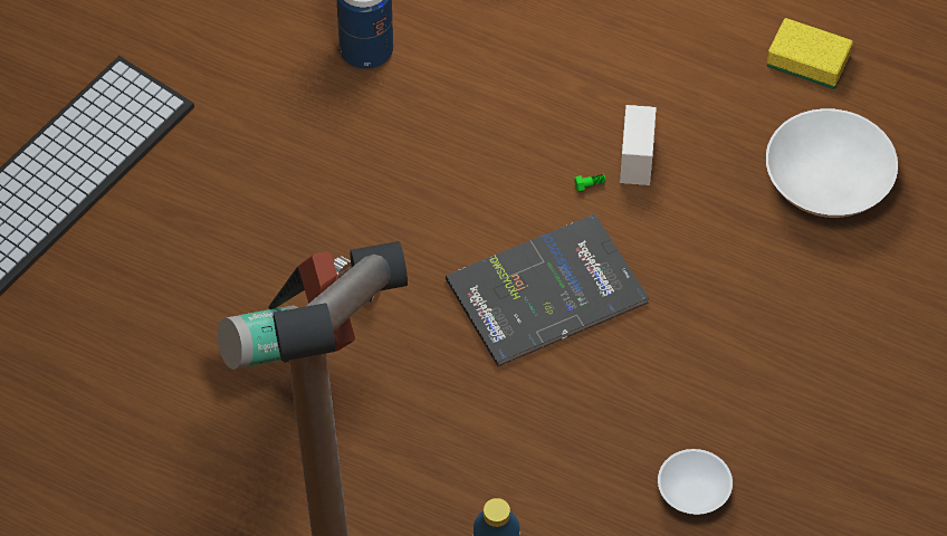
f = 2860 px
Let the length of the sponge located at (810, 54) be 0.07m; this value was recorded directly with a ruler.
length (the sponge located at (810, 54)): 0.07m.
